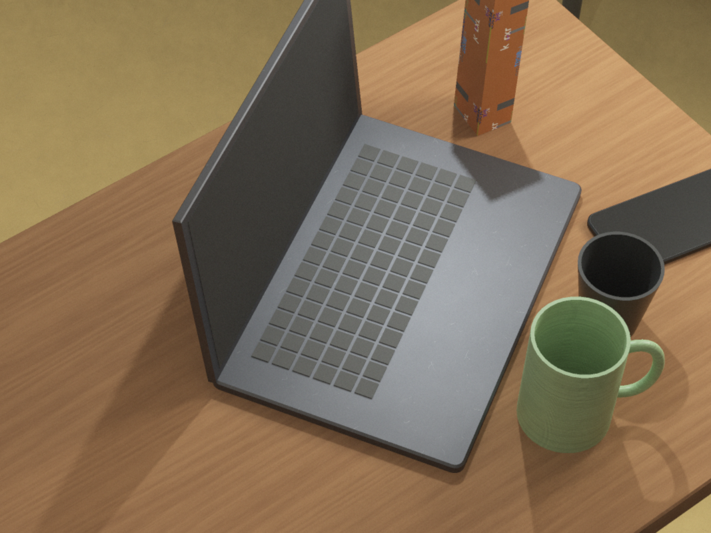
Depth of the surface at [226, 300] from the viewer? 1.59 m
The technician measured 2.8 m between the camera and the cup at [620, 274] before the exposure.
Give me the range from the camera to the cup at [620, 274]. 2.8 m
